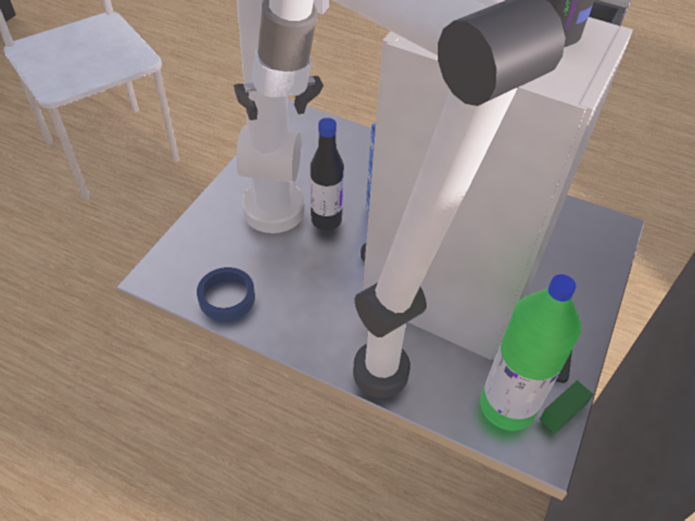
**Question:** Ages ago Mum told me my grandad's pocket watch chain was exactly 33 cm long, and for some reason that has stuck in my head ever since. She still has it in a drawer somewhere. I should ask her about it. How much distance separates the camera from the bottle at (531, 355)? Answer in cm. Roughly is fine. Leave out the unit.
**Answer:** 87

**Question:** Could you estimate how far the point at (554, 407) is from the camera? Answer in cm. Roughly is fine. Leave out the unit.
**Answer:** 102

